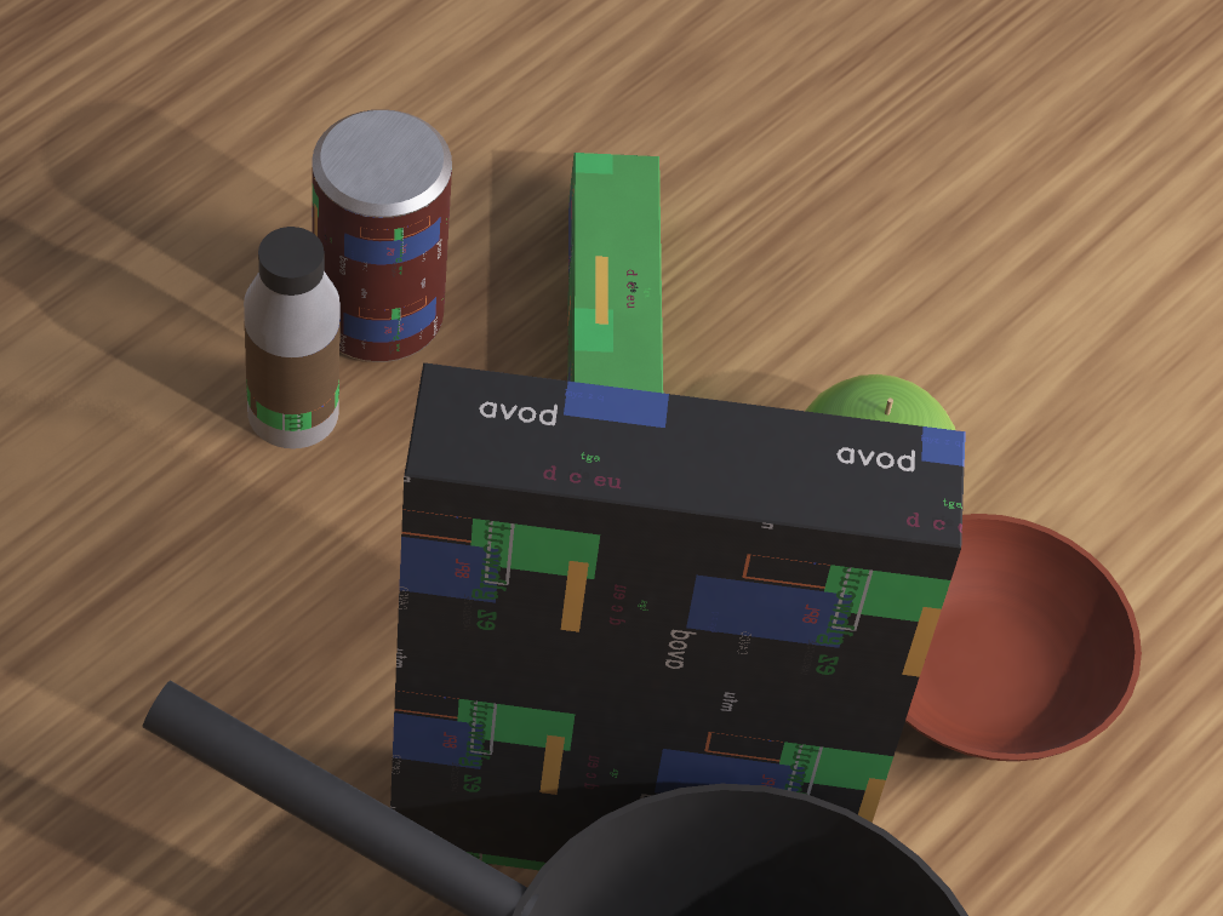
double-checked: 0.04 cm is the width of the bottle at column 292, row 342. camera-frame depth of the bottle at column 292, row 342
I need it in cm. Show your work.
0.04 cm can't be right, so I'll go by the picture.
Actual span ≈ 4.3 cm
Edge pixels: (245, 337), (338, 337)
Apparent span = 338 - 245 = 93 px
Focal length ≈ 2940 px
Distance = focal length × actual span / apparent span = 2940 × 4.3 / 93 = 135.9 cm
